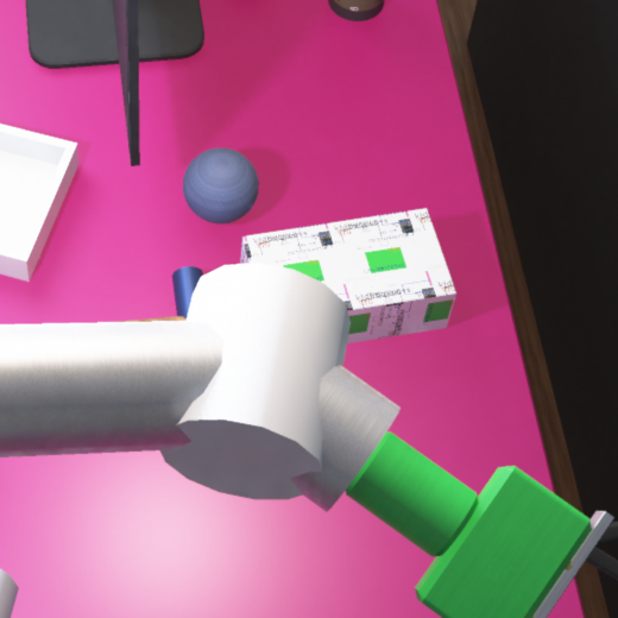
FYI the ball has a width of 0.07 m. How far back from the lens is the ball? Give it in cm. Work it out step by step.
True span = 7.0 cm (given)
Edge pixels: (194, 212), (246, 160)
Span in the image = sqrt((246 - 194)**2 + (212 - 160)**2) = 74 px
Focal length ~ 1580 px
Depth = focal length * true span / span in the image = 1580 * 7.0 / 74 = 149.5 cm
